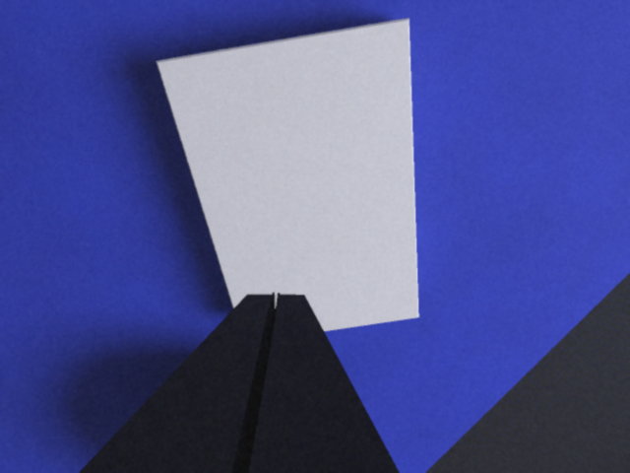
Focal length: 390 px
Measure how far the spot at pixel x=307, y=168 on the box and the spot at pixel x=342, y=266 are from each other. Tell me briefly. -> About 2.7 inches apart.
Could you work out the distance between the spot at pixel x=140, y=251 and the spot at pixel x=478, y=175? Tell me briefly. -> ~9.4 inches
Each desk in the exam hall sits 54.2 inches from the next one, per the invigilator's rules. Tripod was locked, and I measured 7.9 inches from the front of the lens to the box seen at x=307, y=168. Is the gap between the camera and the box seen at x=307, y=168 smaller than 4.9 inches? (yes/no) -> no
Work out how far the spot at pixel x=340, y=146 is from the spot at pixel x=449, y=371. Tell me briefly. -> 8.5 inches
